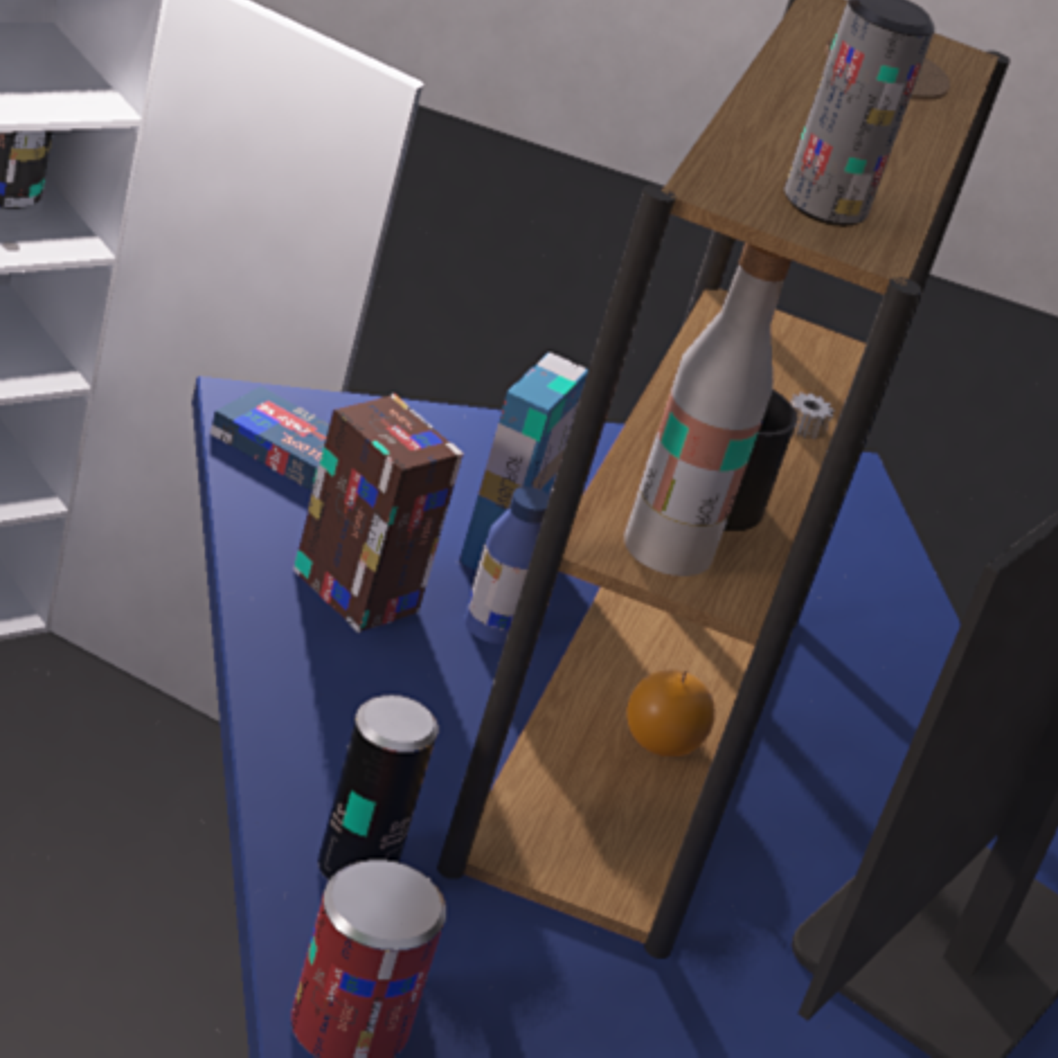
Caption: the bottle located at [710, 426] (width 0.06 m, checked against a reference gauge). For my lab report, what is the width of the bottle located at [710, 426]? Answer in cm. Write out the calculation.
True size ≈ 6.0 cm (as stated)
No estimate is needed, so the answer is 6.0 cm.
